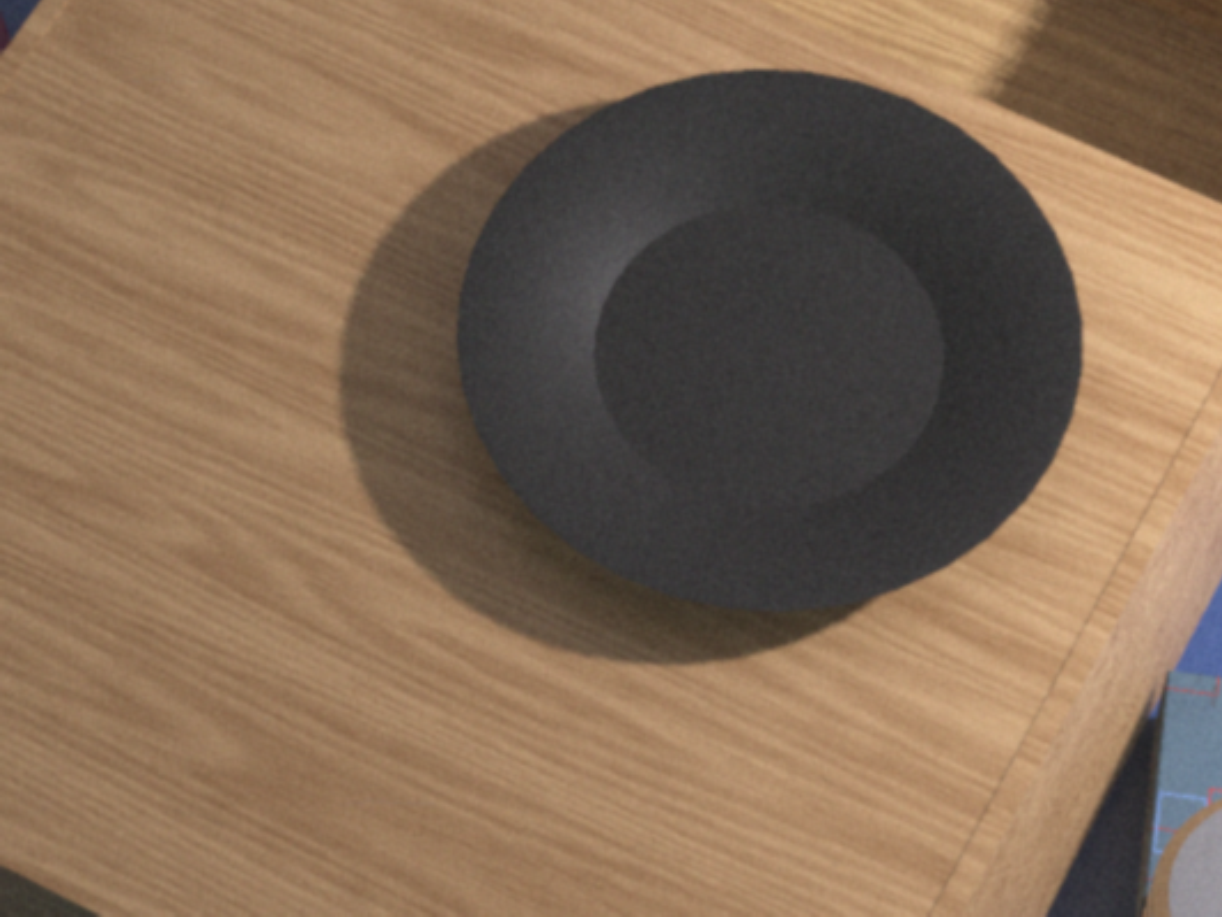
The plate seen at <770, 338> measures 16 cm across.
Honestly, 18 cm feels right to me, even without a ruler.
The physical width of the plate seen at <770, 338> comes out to 16 cm.
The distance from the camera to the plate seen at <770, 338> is 121 cm.
